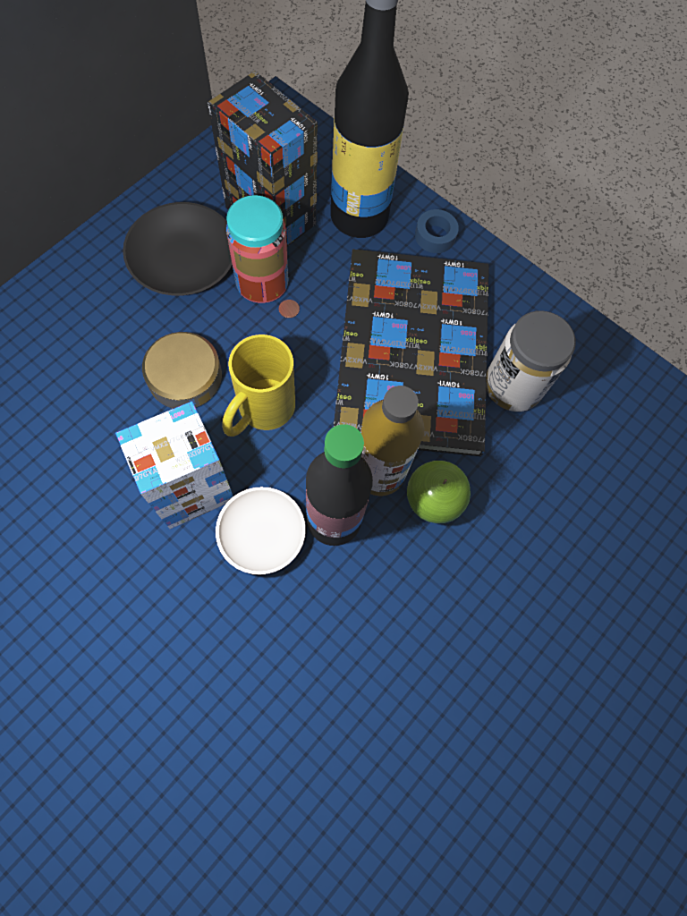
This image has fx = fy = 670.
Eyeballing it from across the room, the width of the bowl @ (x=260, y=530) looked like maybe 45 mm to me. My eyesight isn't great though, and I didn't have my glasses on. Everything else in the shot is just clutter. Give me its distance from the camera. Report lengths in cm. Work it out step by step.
Physical size ≈ 9.2 cm
Opposite edges: (216, 530), (304, 530)
Size in the image = 304 − 216 = 88 px
Depth = focal length × physical size ÷ size in the image = 670 × 9.2 ÷ 88 = 70.0 cm
